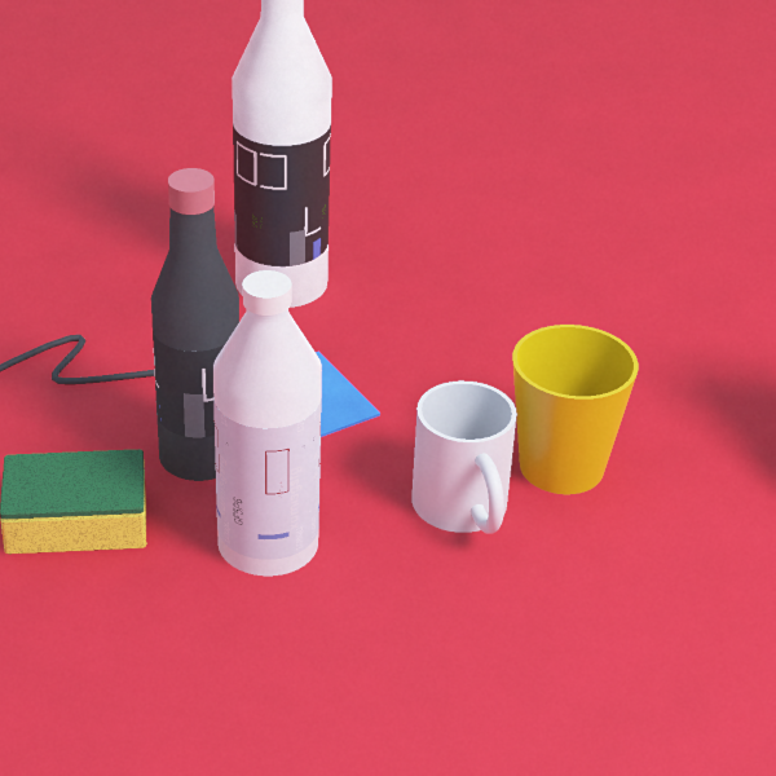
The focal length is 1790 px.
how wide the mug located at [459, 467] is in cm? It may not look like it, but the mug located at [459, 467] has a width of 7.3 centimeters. 7.3
